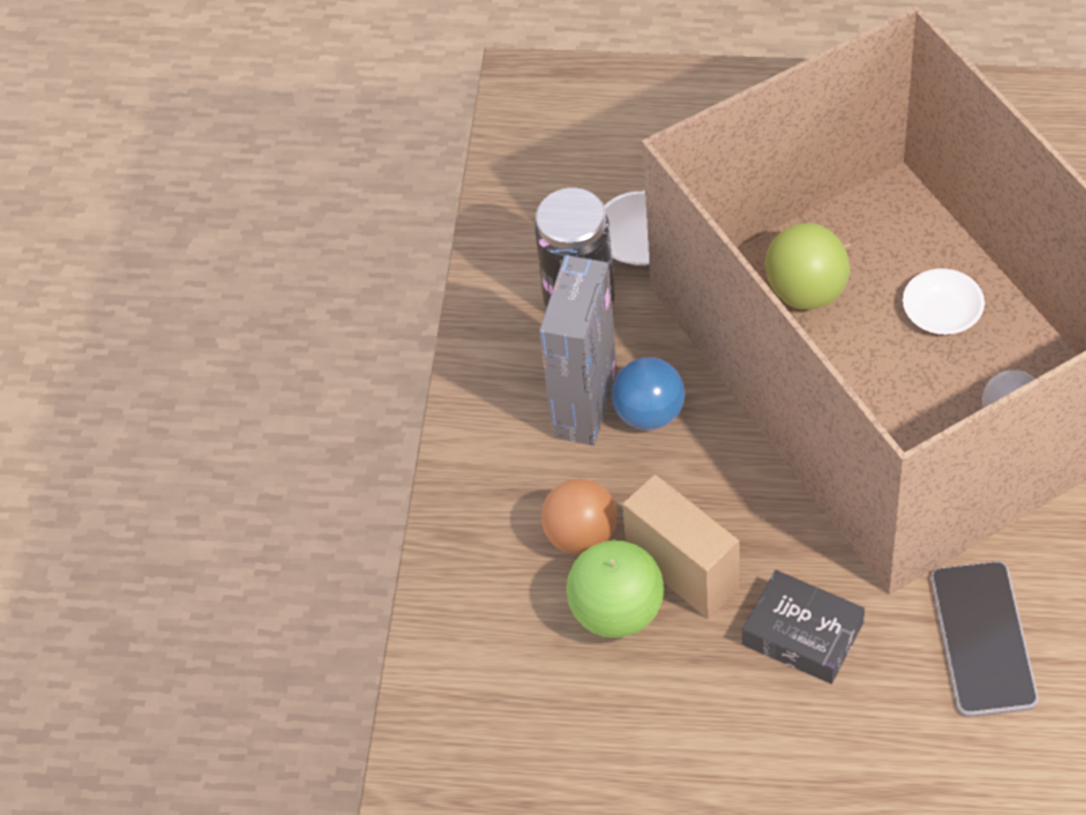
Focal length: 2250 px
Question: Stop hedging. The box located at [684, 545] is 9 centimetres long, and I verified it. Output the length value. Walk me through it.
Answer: Real size = 9.0 cm, as given
Answer: 9.0 cm
